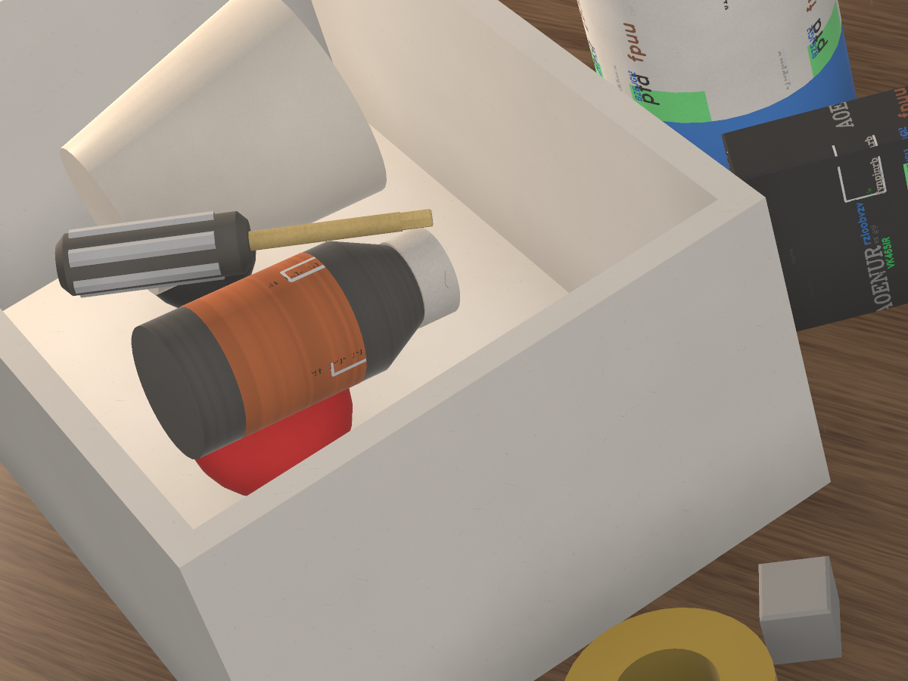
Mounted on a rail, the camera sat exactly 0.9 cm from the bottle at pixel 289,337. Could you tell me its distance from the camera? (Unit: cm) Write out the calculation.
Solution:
0.9 cm can't be right, so I'll go by the picture.
Real span ≈ 4.5 cm
Edges: (269, 266), (329, 396)
Span in pixels = √((329 - 269)² + (396 - 266)²) = 143 px
Focal length ≈ 2870 px
Distance = focal length × real span / span in pixels = 2870 × 4.5 / 143 = 90.3 cm
